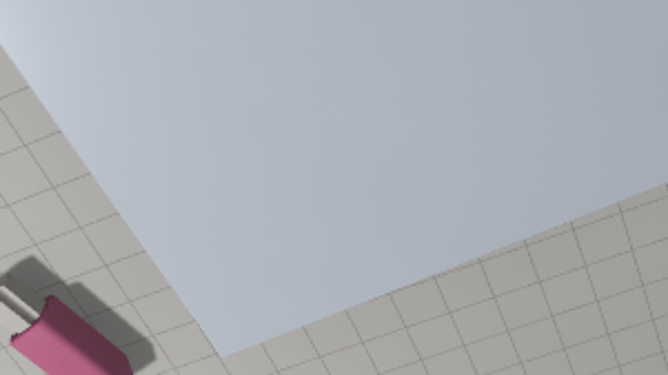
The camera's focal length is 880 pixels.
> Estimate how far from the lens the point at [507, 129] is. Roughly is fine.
Approx. 9in.
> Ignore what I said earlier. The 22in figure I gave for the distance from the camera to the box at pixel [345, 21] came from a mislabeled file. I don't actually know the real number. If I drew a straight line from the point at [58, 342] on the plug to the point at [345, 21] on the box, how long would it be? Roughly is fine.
Approx. 5in.
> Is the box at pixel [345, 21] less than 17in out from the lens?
Yes.
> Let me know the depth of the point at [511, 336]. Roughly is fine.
Approx. 12in.
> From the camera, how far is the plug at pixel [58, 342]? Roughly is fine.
Approx. 11in.
